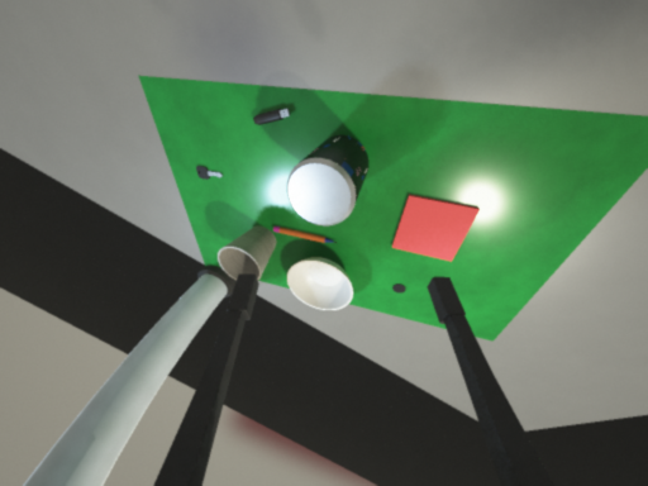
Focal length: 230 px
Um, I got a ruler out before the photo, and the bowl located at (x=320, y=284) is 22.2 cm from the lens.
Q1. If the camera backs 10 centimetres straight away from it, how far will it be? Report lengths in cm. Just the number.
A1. 32.2

